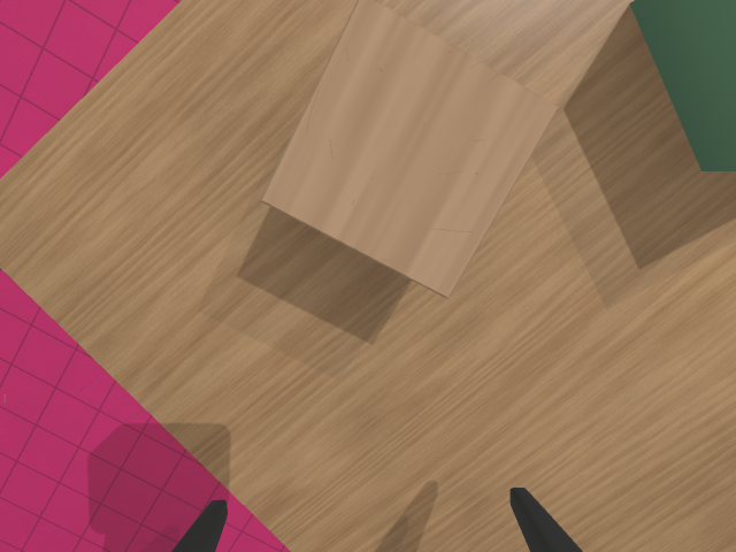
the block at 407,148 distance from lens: 4.1 inches
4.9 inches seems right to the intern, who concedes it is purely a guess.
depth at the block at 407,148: 4.1 inches
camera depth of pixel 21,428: 6.5 inches
